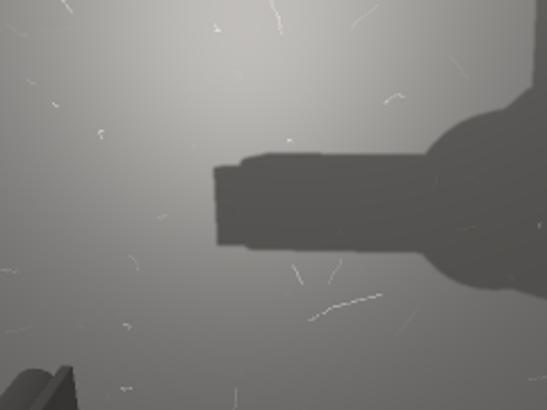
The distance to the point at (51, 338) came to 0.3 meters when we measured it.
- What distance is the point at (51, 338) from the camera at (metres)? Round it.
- 0.3 meters
